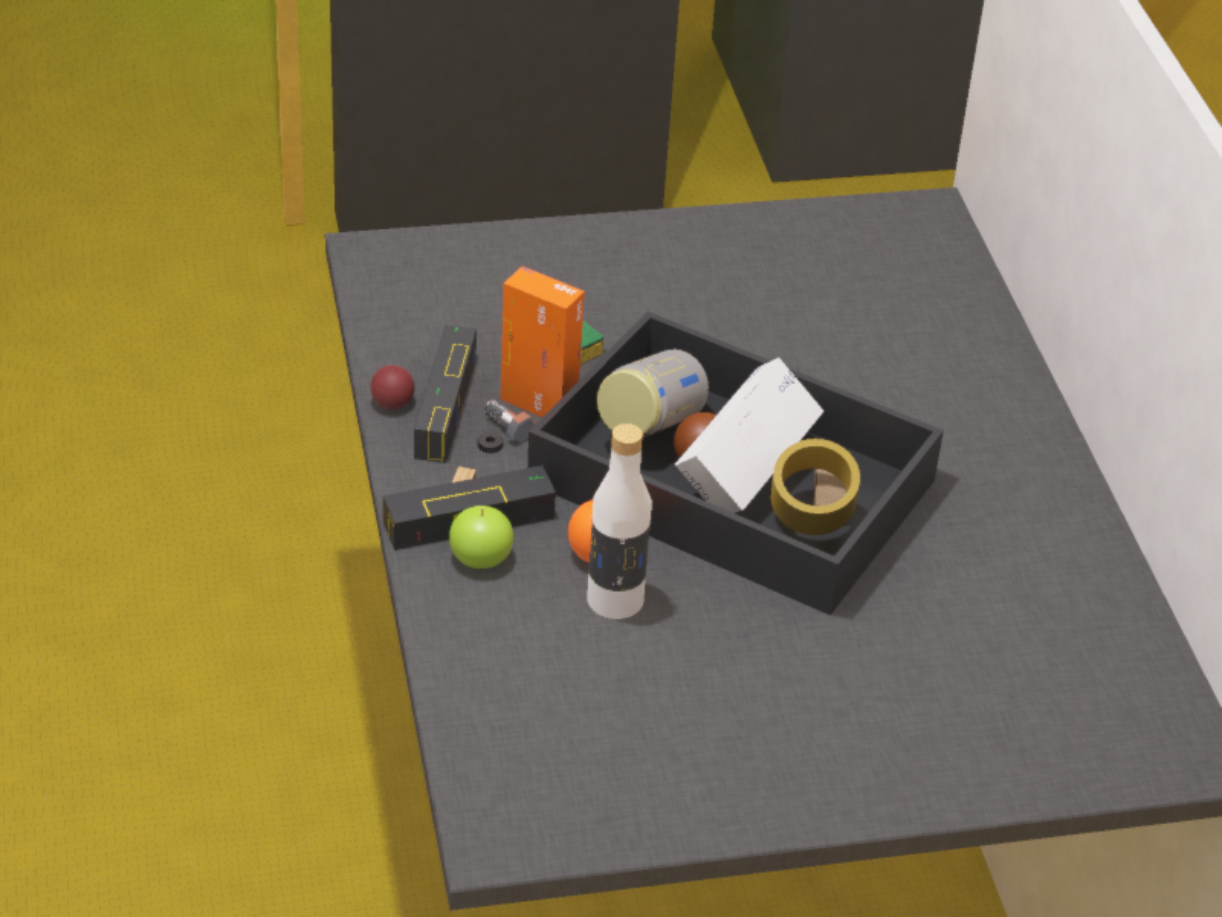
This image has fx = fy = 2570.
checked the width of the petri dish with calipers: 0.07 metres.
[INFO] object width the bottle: 0.06 metres
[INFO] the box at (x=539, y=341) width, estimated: 0.09 metres
